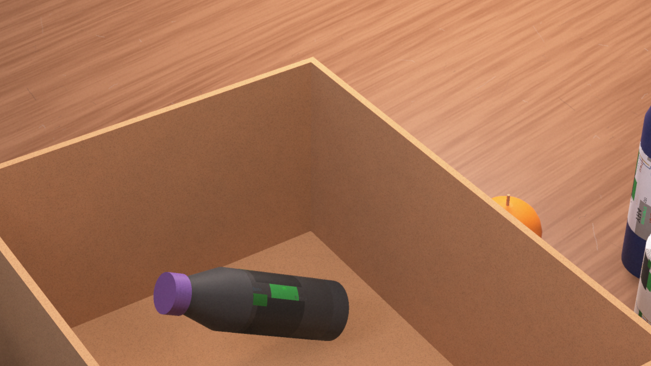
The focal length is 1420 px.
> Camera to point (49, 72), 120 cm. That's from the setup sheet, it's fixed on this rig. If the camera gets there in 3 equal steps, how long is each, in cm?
That comes to 40 cm.
